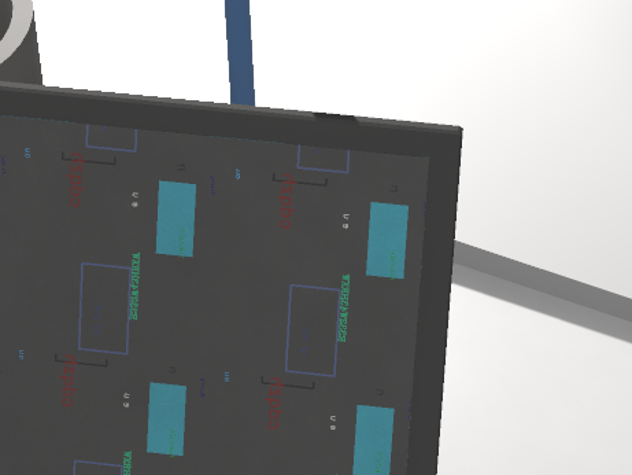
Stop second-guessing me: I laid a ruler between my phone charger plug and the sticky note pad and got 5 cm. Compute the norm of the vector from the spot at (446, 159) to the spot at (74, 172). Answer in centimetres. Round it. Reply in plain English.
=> roughly 12 cm
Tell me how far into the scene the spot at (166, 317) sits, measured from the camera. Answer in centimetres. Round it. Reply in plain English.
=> The depth is 86 cm.
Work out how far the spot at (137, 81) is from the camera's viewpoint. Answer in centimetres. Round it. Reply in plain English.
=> I'd say 111 cm.
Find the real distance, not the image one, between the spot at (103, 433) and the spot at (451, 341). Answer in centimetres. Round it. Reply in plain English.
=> The distance is about 18 cm.
